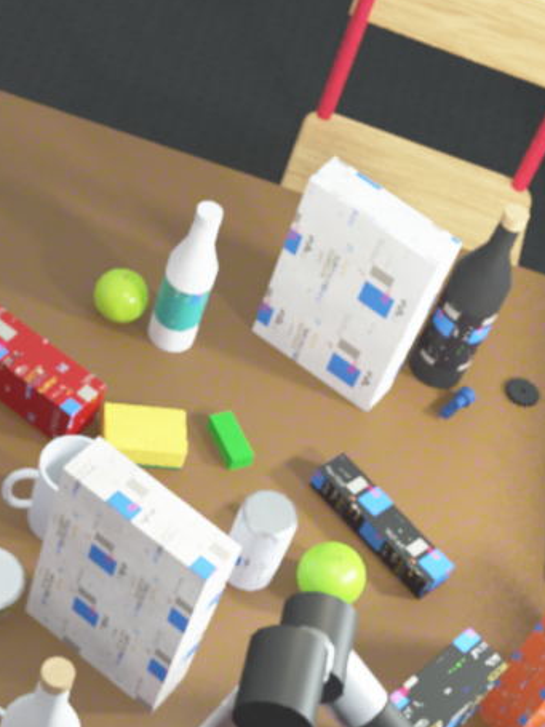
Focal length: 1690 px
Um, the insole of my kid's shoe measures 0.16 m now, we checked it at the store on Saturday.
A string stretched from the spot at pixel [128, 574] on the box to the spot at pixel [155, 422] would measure 0.37 m.
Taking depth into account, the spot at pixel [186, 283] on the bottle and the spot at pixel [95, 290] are 0.15 m apart.
